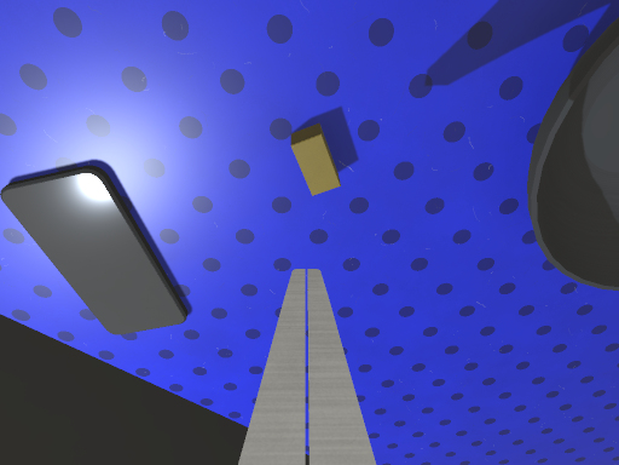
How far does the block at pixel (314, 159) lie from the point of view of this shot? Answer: around 21.8 cm
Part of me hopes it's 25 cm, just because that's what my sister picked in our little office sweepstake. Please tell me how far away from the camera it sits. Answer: around 21.8 cm
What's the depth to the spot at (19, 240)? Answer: around 26.4 cm
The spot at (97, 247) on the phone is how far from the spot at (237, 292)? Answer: around 10.5 cm
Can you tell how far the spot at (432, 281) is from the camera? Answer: around 30.5 cm
